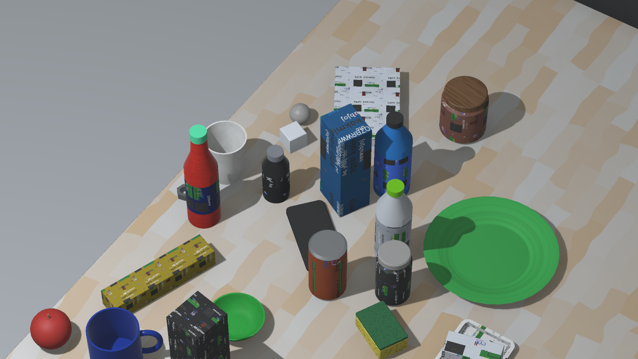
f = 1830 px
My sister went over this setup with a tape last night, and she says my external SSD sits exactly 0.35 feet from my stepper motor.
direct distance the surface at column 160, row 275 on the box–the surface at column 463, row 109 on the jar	2 feet
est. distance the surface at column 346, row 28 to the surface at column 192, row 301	3 feet
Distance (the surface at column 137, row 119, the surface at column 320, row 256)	5 feet
